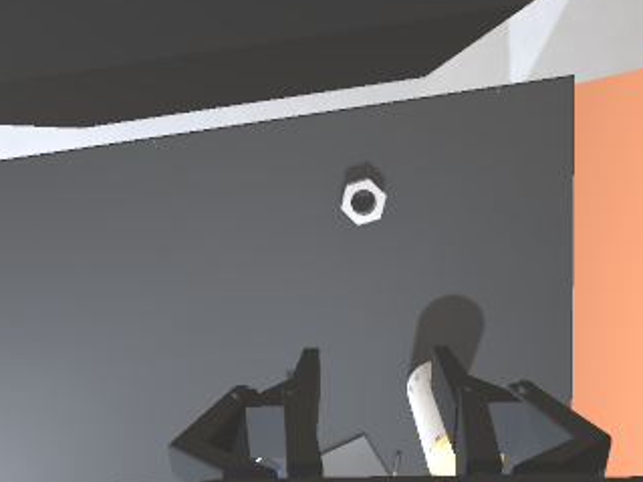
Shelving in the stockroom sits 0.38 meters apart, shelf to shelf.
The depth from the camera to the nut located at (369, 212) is 0.406 meters.
